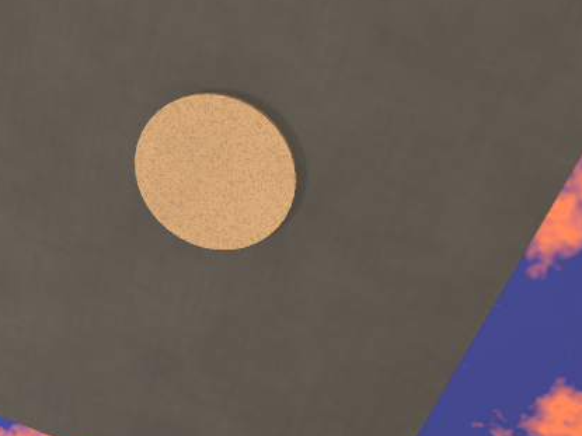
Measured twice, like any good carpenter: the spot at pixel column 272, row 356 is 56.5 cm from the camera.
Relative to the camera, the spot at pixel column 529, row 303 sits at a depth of 50.5 cm.
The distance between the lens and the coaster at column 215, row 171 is 49.7 cm.
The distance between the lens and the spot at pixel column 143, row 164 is 50.4 cm.
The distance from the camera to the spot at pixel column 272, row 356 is 56.5 cm.
